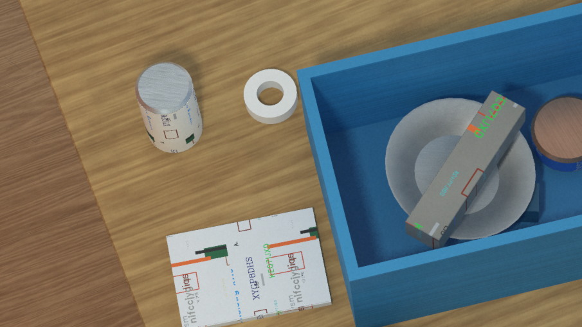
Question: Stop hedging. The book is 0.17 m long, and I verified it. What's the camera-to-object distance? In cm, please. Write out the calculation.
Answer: Physical size ≈ 17.0 cm (given)
Edge pixels: (175, 284), (321, 256)
Size in the image = √((321 - 175)² + (284 - 256)²) = 149 px
Focal length ≈ 2750 px
Depth = focal length × physical size / size in the image = 2750 × 17.0 / 149 = 313.8 cm
